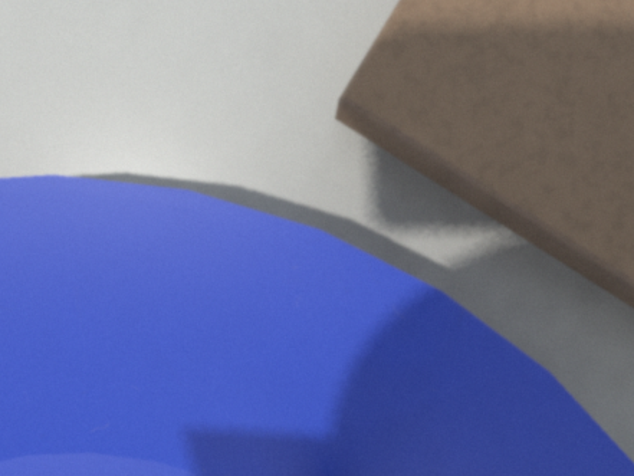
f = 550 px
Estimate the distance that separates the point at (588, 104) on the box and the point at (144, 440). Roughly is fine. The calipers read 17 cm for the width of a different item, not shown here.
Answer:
About 10 cm.
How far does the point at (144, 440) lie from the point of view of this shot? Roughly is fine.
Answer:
About 11 cm.
